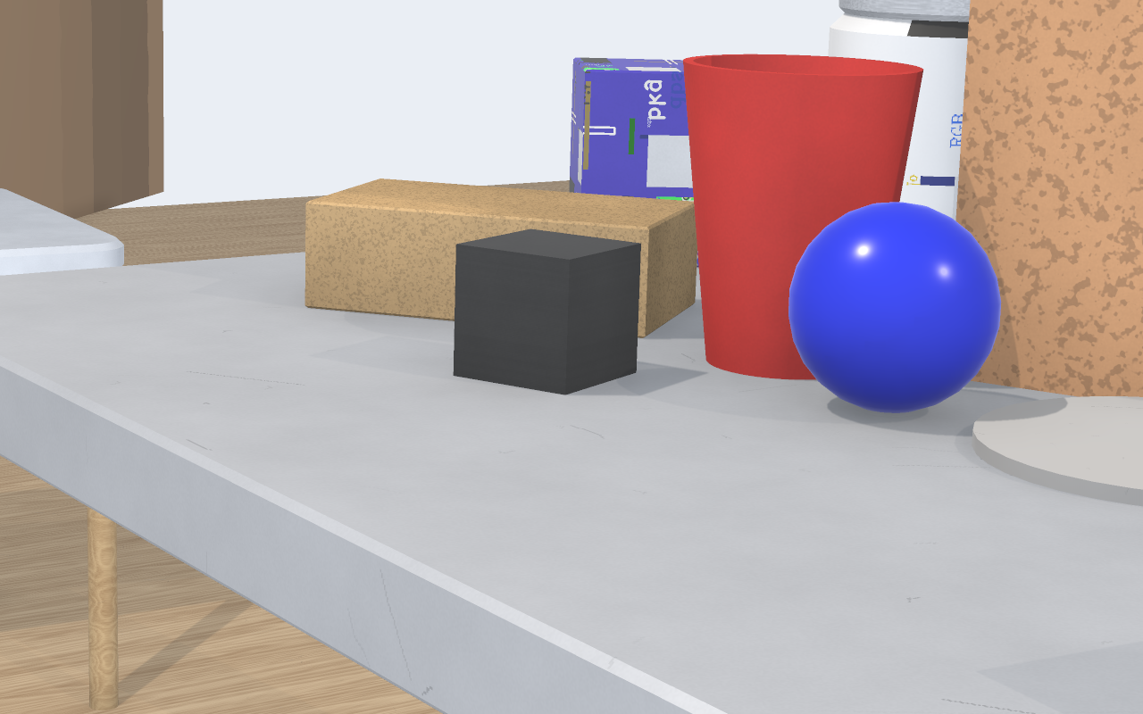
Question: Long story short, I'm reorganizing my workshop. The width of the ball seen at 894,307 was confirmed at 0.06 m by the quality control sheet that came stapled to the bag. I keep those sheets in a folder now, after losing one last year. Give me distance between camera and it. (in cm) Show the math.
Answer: Real size ≈ 6.0 cm (from the question)
Edge pixels: (788, 307), (1000, 307)
Apparent size = 1000 - 788 = 212 px
Focal length ≈ 2340 px
Distance from the camera = focal length * real size / apparent size = 2340 * 6.0 / 212 = 66.2 cm
